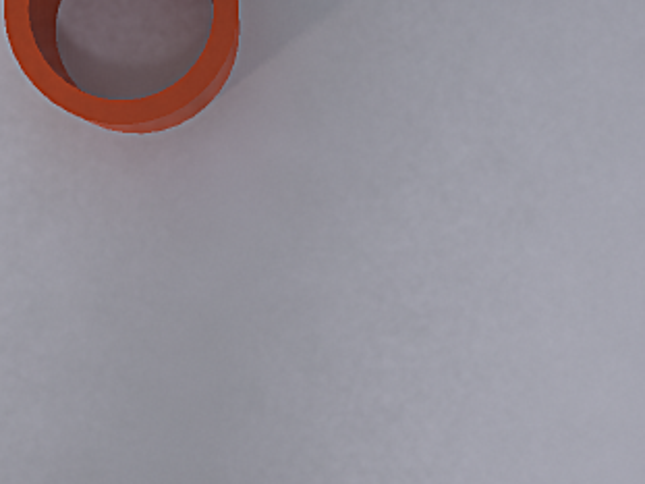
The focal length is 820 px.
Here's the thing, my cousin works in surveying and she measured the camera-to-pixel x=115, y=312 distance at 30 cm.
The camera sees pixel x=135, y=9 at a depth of 29.4 cm.
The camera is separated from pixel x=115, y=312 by 30 cm.
